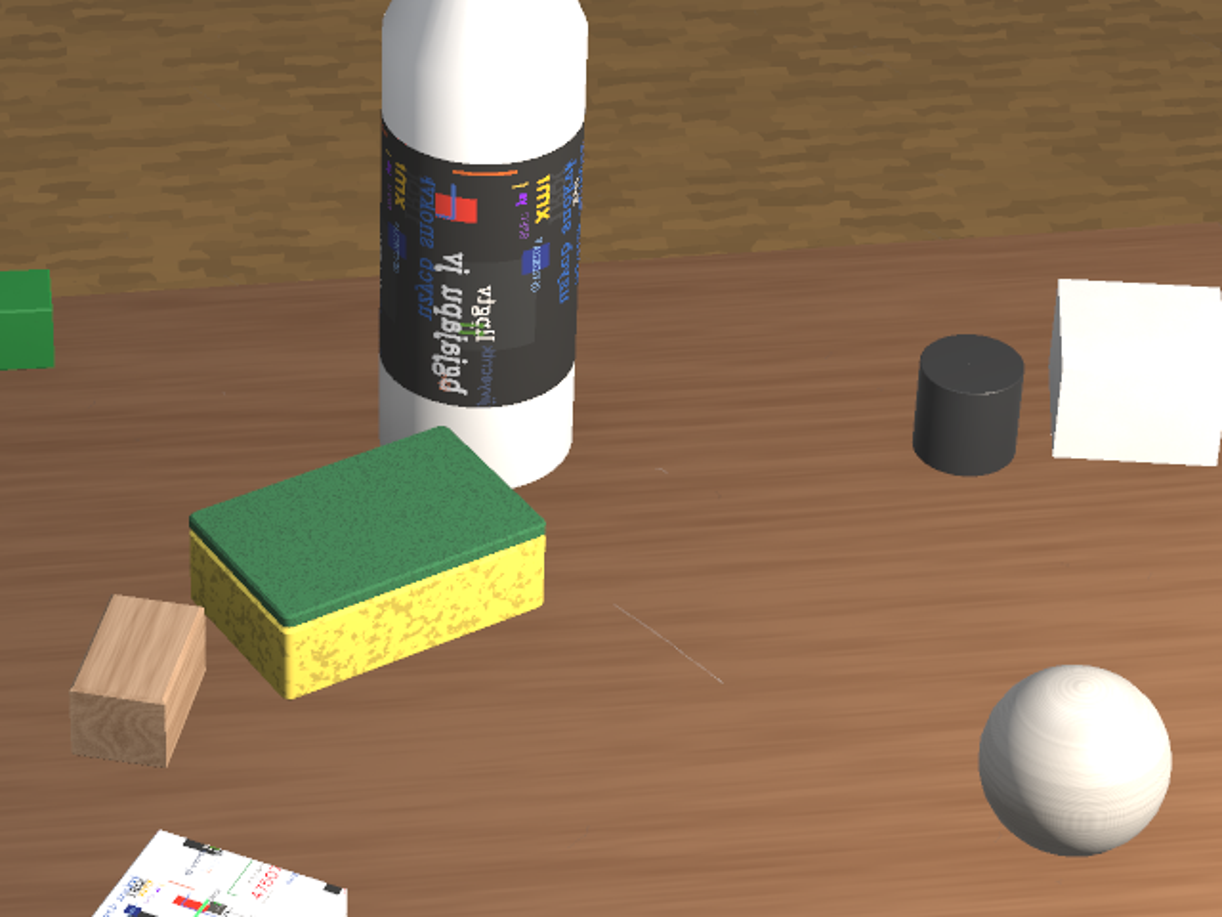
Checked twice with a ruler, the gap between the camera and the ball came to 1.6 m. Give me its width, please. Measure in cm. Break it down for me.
Depth: about 160.0 cm (given)
Edge pixels: (978, 761), (1169, 761)
Span in the image = 1169 - 978 = 191 px
Focal length: about 4730 px
Actual span = depth * span in the image / focal length = 160.0 * 191 / 4730 = 6.5 cm
